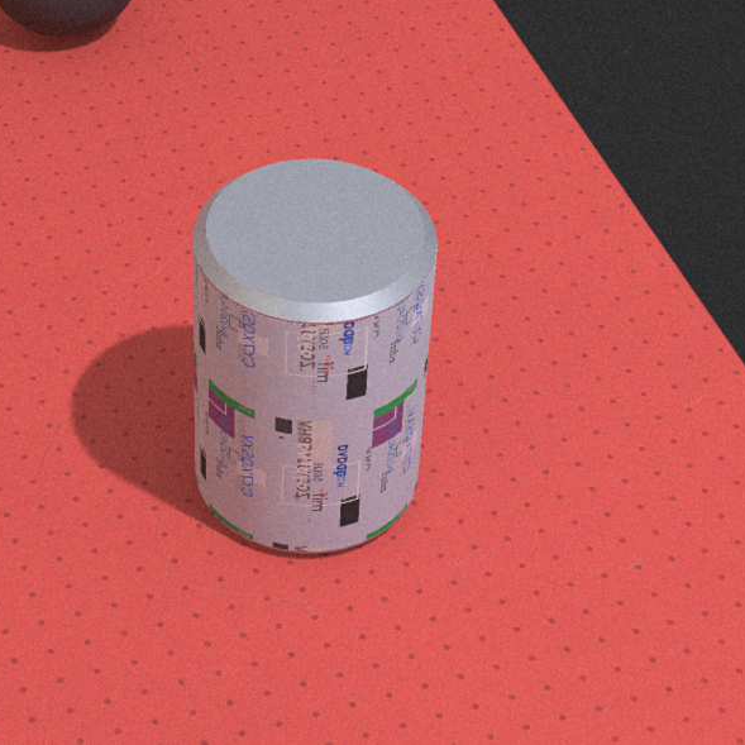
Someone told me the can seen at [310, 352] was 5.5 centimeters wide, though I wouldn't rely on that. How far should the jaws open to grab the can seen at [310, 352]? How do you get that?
Depth ≈ 69.7 cm
Edges: (194, 356), (428, 356)
Span in the image = 428 − 194 = 234 px
Focal length ≈ 2280 px
True span = depth × span in the image / focal length = 69.7 × 234 / 2280 = 7.2 cm
